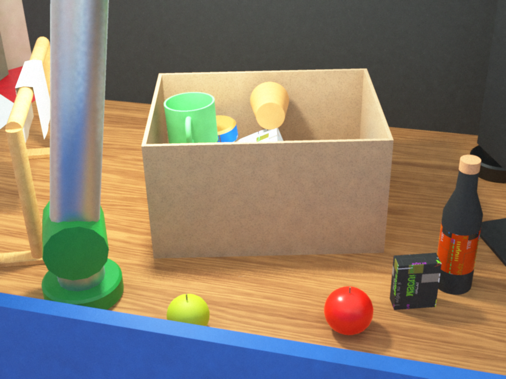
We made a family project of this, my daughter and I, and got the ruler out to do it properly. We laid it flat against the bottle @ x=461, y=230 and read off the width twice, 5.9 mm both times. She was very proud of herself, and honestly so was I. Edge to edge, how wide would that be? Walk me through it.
5.9 mm can't be right, so I'll go by the picture.
Depth ≈ 116.1 cm
Opposite edges: (441, 221), (480, 227)
Apparent size = √((480 - 441)² + (227 - 221)²) = 39 px
Focal length ≈ 760 px
Physical size = depth × apparent size / focal length = 116.1 × 39 / 760 = 6.0 cm
